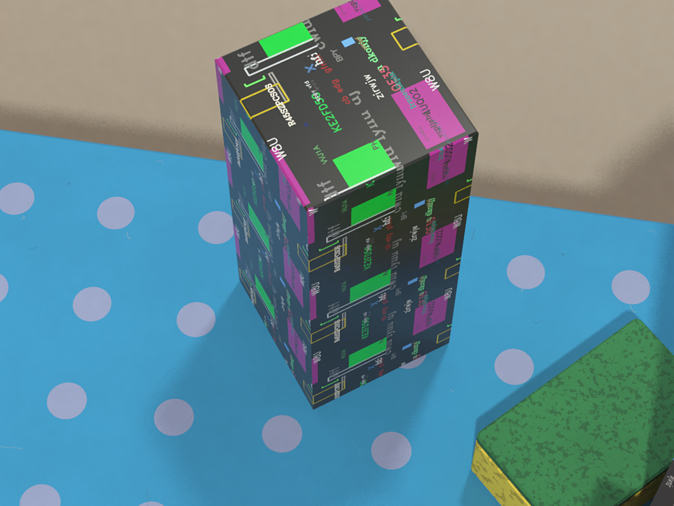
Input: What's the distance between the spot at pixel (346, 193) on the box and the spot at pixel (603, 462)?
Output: 18.5 centimetres
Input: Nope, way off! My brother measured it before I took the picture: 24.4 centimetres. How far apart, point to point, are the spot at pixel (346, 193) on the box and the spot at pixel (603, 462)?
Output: 24.4 centimetres
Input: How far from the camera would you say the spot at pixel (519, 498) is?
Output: 92.2 centimetres
